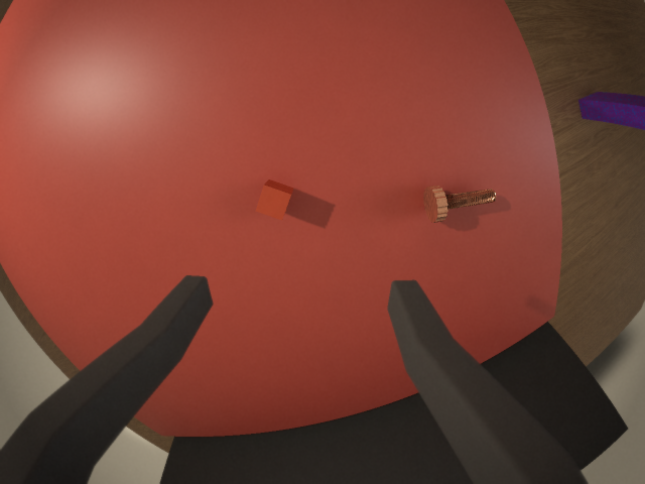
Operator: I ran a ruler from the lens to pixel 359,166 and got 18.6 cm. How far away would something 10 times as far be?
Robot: 186 cm
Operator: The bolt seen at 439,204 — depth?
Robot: 17.1 cm
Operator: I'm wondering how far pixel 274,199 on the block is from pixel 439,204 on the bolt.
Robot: 11.8 cm
